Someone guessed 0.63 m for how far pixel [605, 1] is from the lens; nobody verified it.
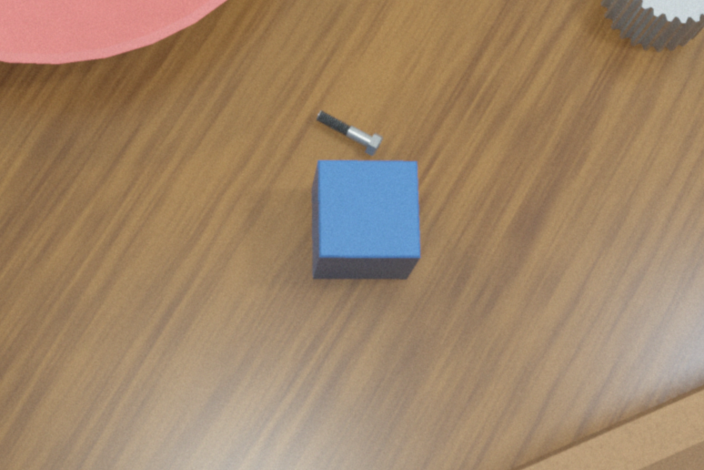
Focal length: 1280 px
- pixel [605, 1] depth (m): 0.41
